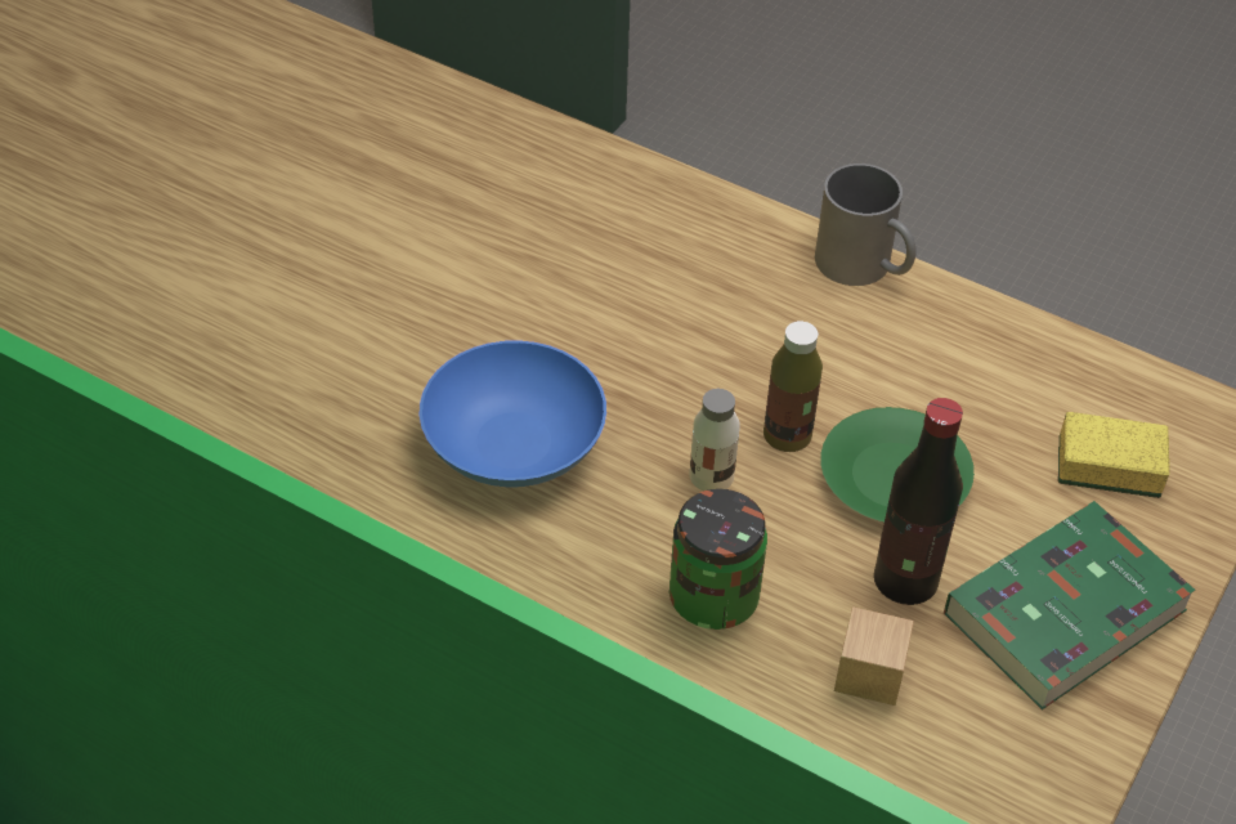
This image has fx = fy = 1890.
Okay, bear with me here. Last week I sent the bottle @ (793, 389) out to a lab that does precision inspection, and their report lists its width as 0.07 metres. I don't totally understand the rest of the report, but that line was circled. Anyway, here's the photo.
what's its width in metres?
0.07 metres.
